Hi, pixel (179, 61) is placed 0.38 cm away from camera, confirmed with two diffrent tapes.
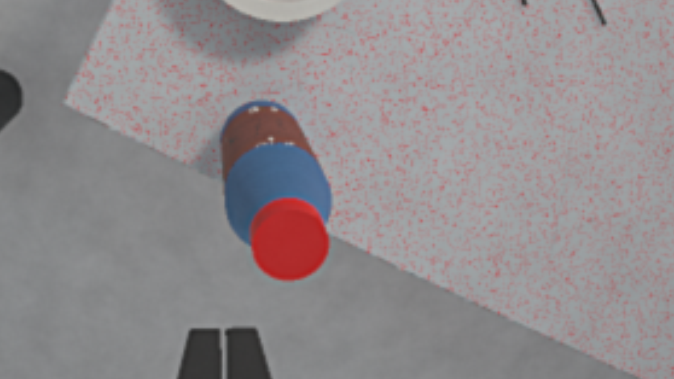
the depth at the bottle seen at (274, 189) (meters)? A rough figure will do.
About 0.28 m.
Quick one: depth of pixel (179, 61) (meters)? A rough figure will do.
That 0.38 cm doesn't fit this picture. I'd estimate 0.38 m.
